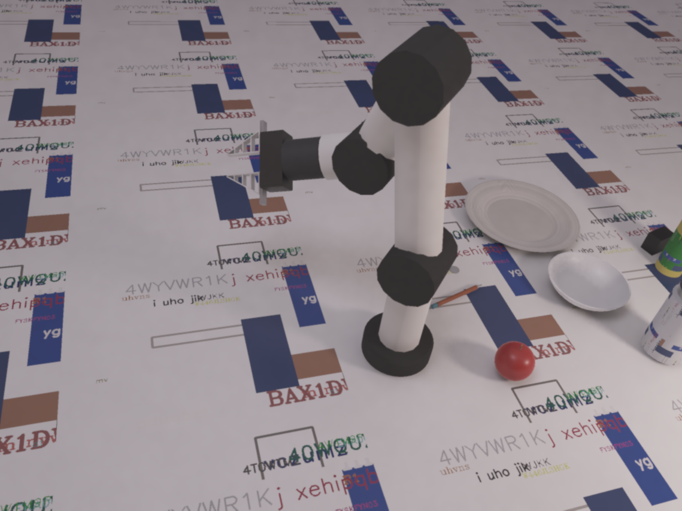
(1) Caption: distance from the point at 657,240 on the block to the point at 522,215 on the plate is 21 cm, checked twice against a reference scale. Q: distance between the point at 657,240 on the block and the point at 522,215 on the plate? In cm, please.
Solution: 21 cm
